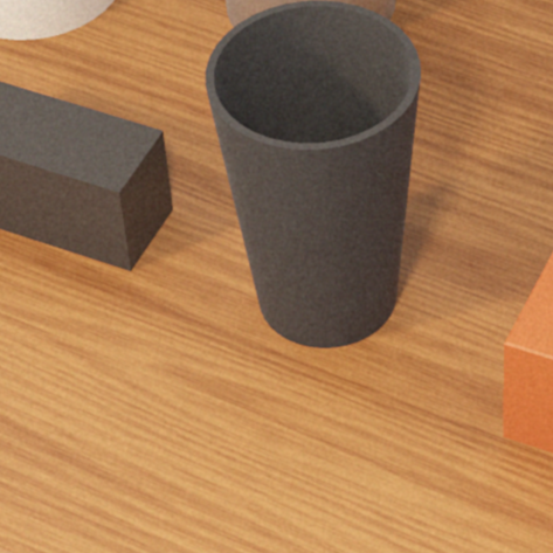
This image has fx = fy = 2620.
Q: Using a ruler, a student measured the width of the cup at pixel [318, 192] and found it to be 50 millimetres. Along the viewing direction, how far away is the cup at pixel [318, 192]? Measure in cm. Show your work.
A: Real size ≈ 5.0 cm (as stated)
Opposite edges: (233, 195), (412, 151)
Size in pixels = sqrt((412 - 233)^2 + (195 - 151)^2) = 184 px
Depth = focal length * real size / size in pixels = 2620 * 5.0 / 184 = 71.2 cm
